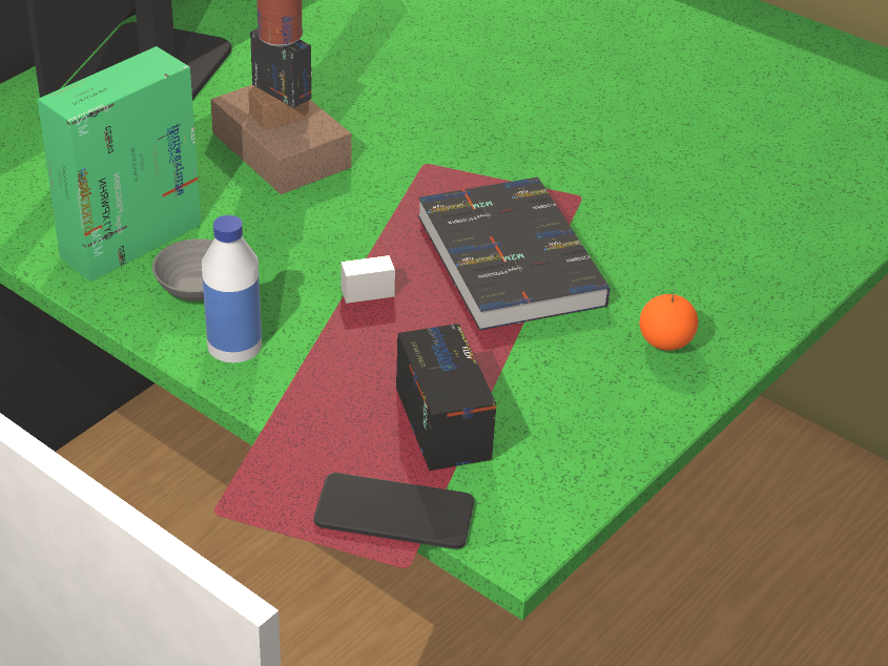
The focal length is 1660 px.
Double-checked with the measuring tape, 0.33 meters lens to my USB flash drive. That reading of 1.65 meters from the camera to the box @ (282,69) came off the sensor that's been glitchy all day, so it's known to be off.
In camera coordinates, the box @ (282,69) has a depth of 1.99 meters.
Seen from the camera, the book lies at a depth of 1.88 meters.
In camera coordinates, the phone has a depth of 1.61 meters.
